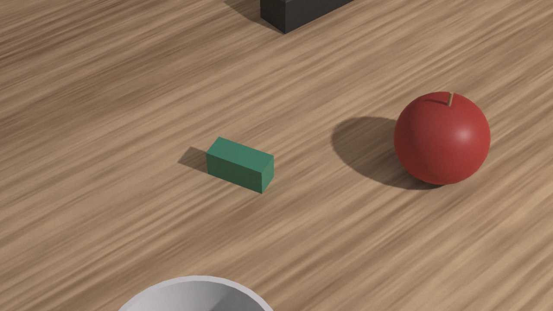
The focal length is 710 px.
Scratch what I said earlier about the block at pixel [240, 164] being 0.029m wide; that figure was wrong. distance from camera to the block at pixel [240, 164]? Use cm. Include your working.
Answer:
True span ≈ 2.6 cm
Opposite edges: (233, 182), (246, 146)
Apparent span = sqrt((246 - 233)^2 + (182 - 146)^2) = 38 px
Depth = focal length * true span / apparent span = 710 * 2.6 / 38 = 48.6 cm
